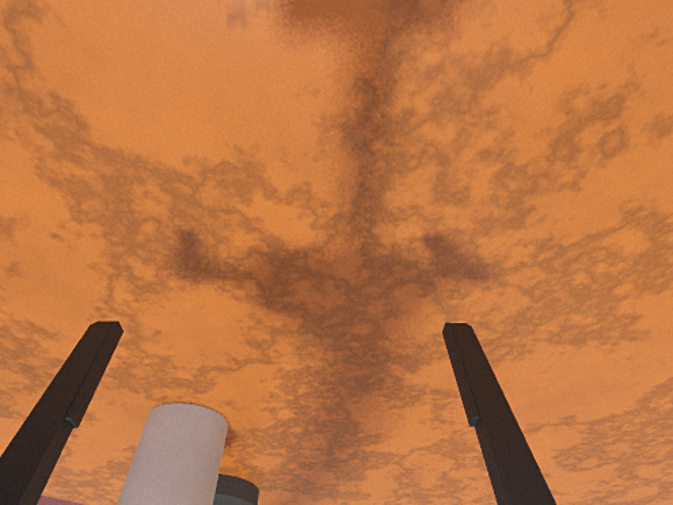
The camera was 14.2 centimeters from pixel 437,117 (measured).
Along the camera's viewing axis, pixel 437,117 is 14.2 centimeters out.
